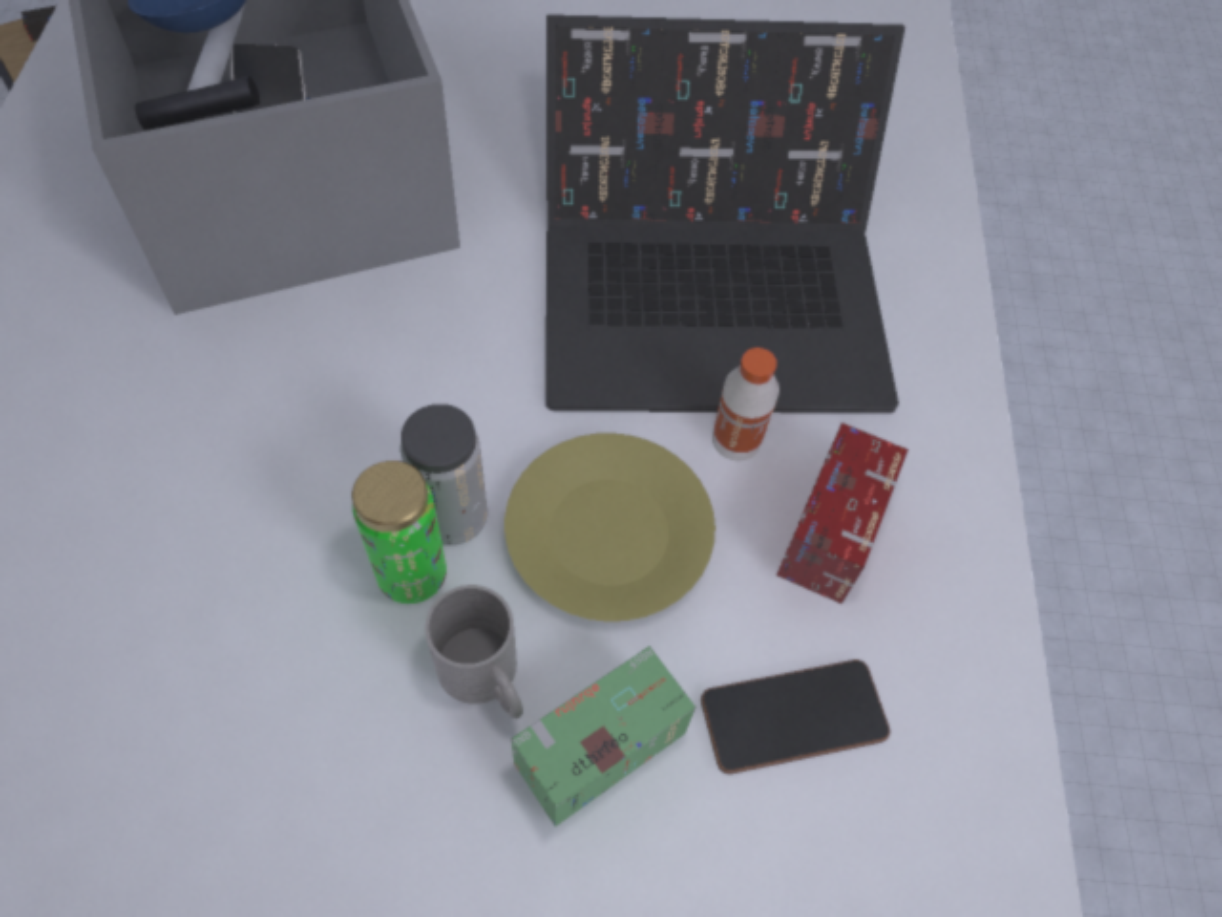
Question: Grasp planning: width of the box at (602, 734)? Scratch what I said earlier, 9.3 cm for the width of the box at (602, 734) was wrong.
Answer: The box at (602, 734): about 7.6 cm.

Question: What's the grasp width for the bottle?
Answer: 4.4 cm or so.

